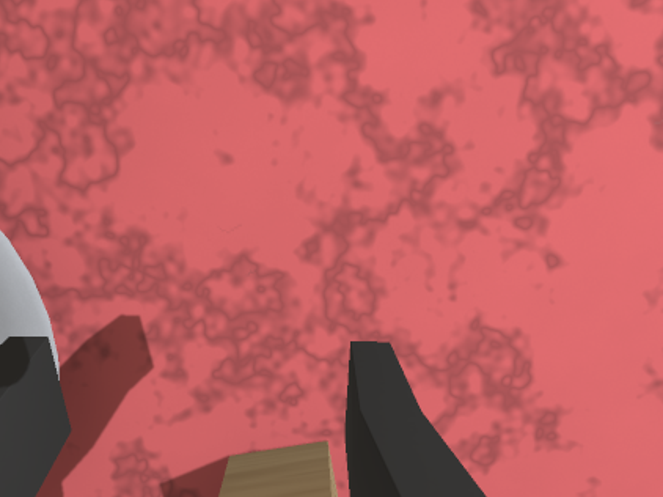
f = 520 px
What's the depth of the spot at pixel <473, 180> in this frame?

17.8cm

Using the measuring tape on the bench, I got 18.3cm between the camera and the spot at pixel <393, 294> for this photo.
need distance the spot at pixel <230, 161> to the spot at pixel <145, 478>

12.3cm

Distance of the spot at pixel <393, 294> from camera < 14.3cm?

no

